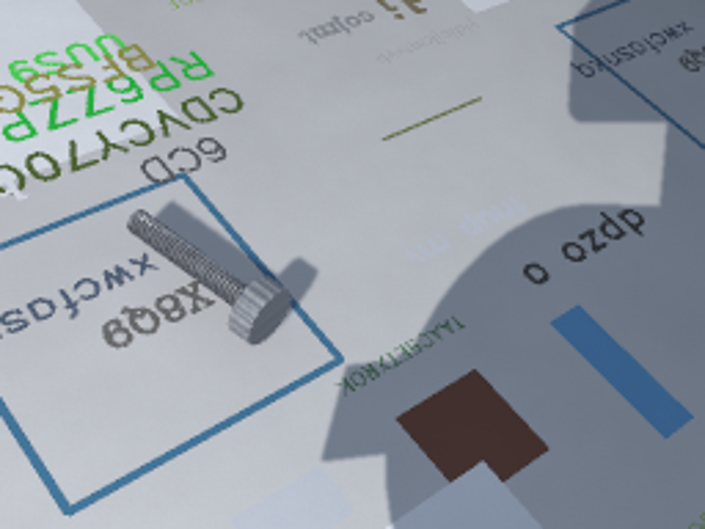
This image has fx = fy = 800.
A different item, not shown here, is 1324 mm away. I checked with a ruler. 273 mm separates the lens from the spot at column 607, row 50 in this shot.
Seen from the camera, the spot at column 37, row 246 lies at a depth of 189 mm.
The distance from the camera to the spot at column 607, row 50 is 273 mm.
